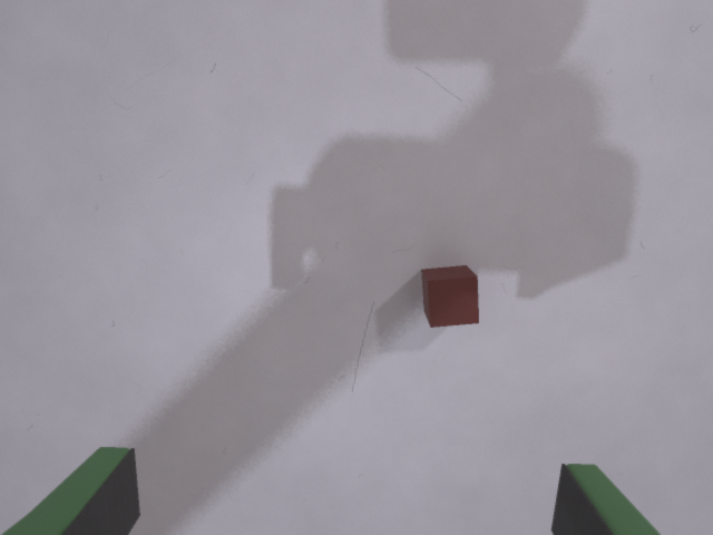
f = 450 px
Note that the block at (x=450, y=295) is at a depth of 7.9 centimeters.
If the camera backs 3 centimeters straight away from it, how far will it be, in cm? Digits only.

10.9

